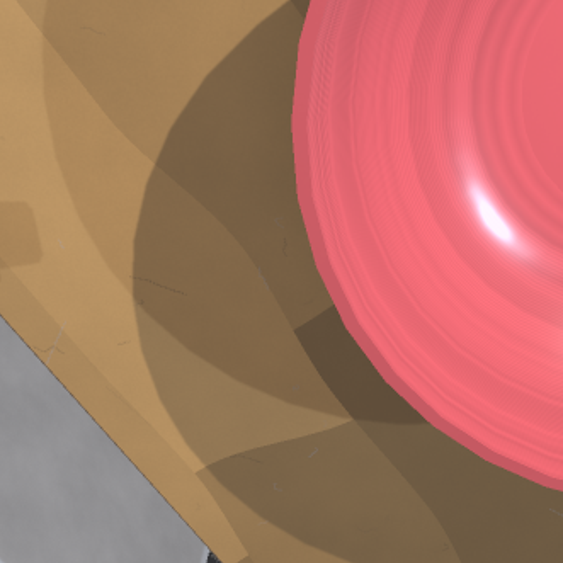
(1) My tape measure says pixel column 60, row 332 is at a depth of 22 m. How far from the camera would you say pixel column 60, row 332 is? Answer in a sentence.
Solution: 22 m can't be right. It looks like about 0.238 m.
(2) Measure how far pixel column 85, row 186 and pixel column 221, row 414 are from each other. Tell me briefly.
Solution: Just about 0.08 m.
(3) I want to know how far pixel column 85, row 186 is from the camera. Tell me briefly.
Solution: About 0.217 m.
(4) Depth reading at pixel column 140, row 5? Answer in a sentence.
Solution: I'd estimate 0.194 m.
